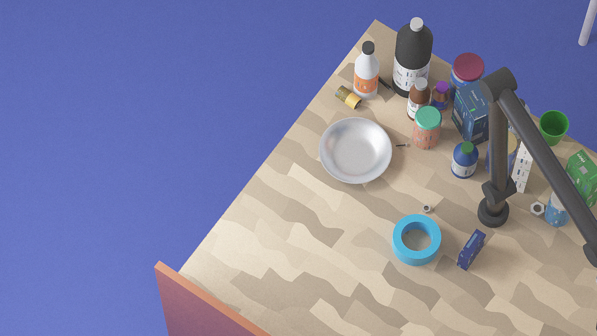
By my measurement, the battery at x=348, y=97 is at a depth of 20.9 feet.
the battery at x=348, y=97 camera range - 20.9 feet
